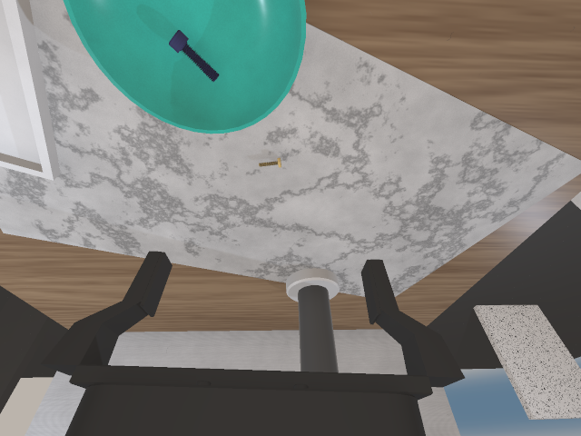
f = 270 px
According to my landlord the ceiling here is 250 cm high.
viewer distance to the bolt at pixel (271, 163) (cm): 27
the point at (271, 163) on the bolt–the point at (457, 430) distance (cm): 66.2
